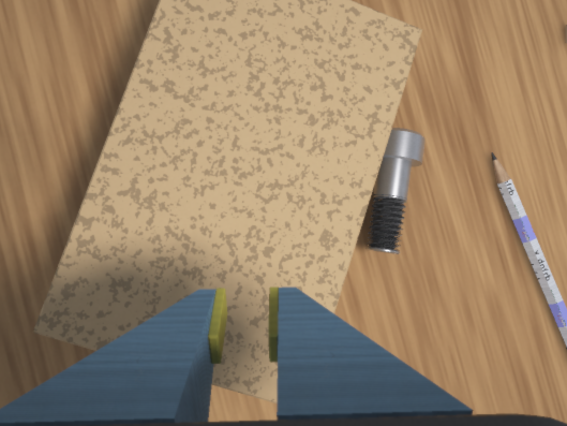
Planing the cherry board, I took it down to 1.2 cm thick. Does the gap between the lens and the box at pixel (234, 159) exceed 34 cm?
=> No
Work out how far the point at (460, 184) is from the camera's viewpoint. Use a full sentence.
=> The camera is separated from the point at (460, 184) by 32 cm.
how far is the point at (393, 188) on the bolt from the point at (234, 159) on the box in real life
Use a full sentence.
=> Between the point at (234, 159) on the box and the point at (393, 188) on the bolt, the distance is 11 cm.
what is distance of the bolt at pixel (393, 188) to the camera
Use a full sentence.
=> The range from the camera to the bolt at pixel (393, 188) is 29 cm.
